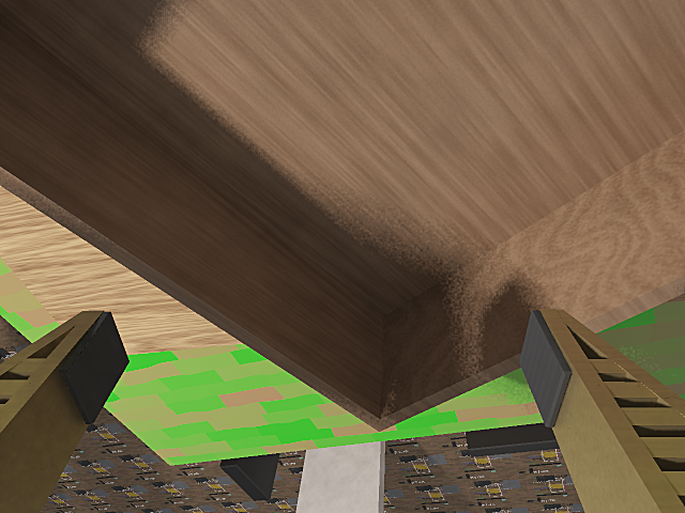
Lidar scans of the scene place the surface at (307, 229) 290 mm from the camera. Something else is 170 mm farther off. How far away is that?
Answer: 460 mm
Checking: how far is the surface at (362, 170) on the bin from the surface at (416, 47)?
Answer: About 70 mm
